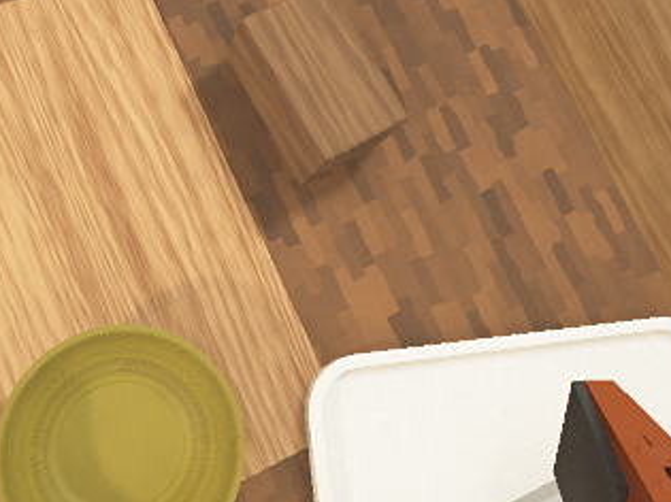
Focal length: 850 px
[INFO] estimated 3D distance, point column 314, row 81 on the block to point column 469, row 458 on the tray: 208 millimetres
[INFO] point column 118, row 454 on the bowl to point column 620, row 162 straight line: 578 millimetres
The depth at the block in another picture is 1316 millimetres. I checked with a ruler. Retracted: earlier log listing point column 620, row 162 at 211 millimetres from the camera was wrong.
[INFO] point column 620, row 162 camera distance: 813 millimetres
